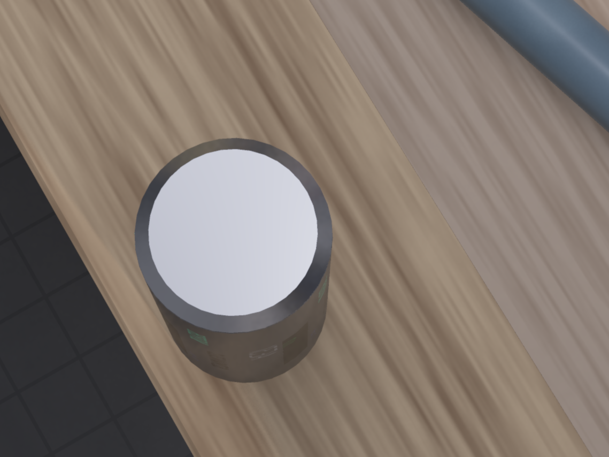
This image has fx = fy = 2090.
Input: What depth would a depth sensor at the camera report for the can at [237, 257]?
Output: 555 millimeters.
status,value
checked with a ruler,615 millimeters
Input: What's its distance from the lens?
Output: 615 millimeters.
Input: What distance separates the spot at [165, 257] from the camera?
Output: 615 millimeters.
